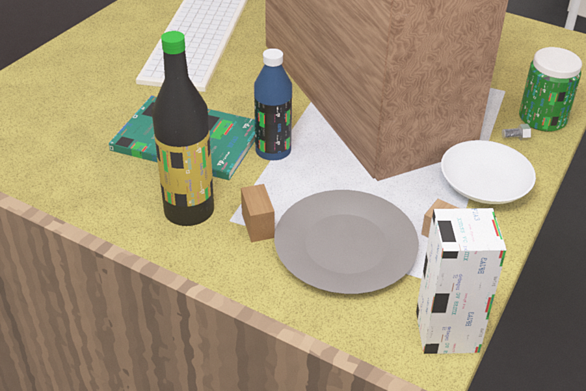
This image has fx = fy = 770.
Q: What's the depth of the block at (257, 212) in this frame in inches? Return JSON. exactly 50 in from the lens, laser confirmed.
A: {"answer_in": 50}
